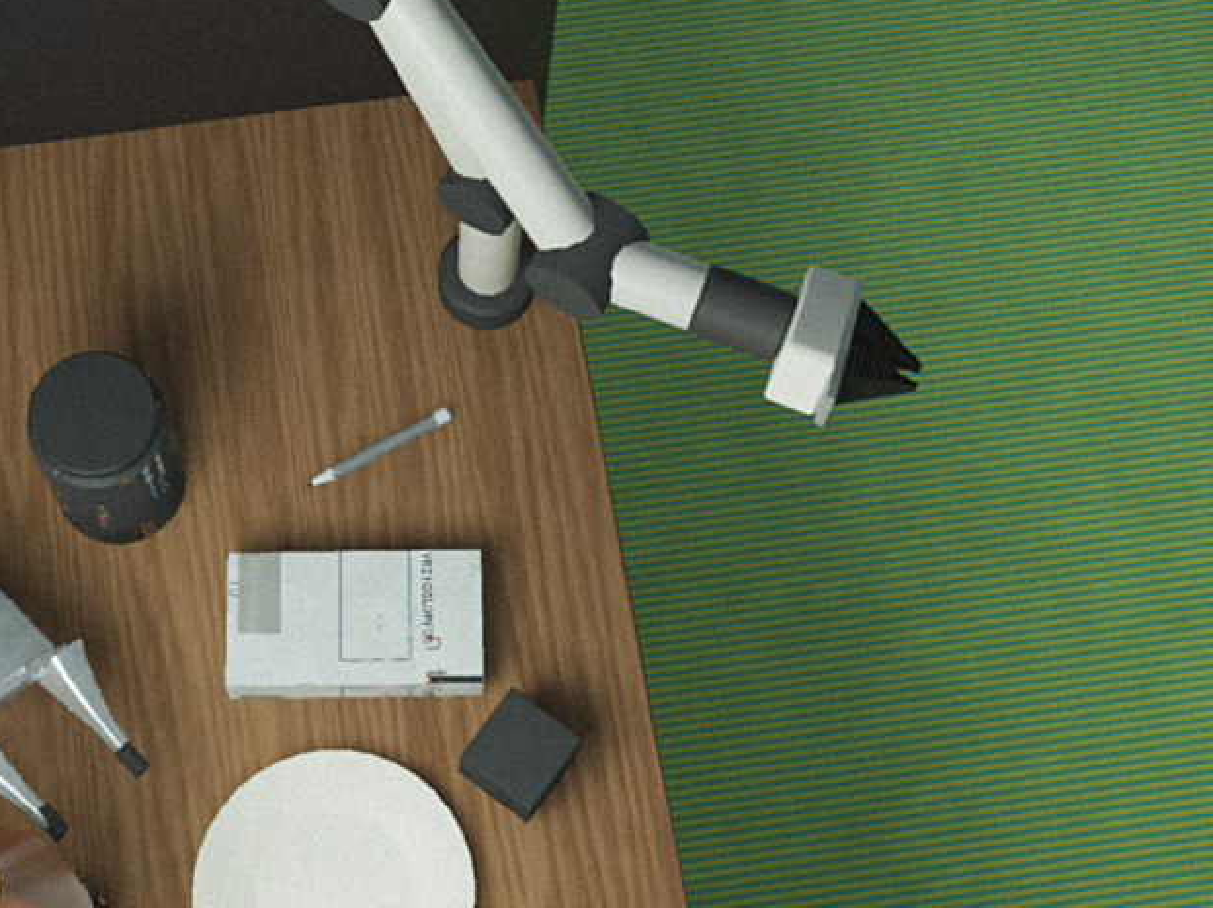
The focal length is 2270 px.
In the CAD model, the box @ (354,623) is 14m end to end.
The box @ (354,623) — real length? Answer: I think there's been a mix-up: it looks like 0.17m, not 14m.
